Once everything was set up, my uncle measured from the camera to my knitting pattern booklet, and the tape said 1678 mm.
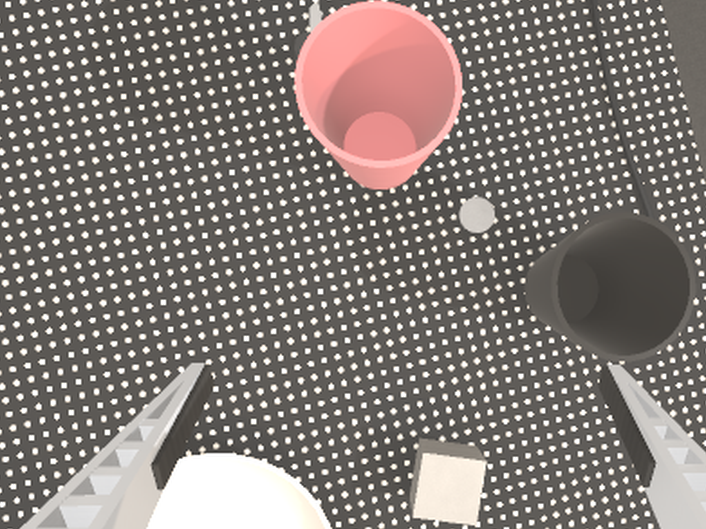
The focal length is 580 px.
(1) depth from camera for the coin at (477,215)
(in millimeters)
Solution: 359
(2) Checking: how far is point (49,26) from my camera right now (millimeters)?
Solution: 381
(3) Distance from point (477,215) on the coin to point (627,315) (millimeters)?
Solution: 109
